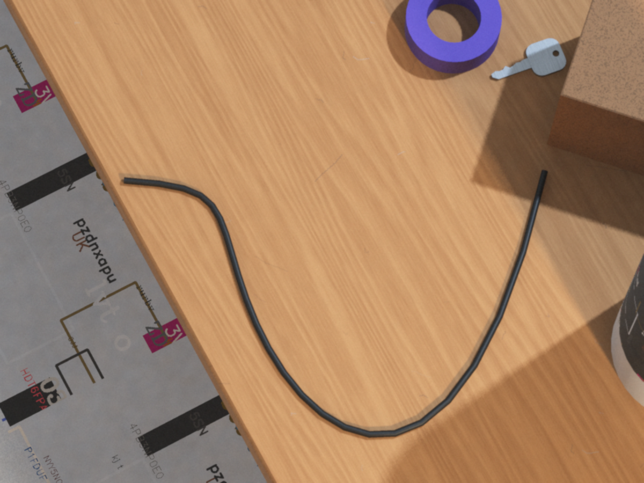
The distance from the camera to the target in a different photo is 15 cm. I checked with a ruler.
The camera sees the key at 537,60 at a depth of 166 cm.
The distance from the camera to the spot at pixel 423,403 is 160 cm.
